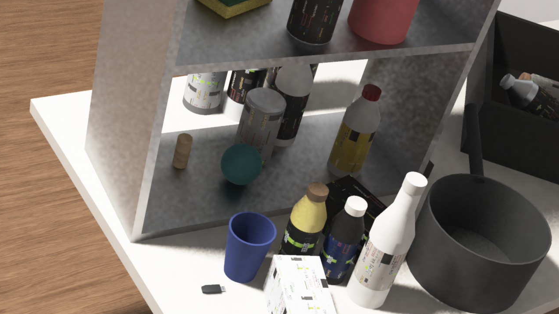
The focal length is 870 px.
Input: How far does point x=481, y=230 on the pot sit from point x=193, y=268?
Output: about 0.51 m
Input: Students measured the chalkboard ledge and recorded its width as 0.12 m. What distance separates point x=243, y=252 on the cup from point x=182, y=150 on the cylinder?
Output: about 0.24 m
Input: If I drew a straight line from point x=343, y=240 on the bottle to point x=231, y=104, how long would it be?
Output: about 0.41 m
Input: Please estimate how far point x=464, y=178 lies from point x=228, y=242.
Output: about 0.42 m
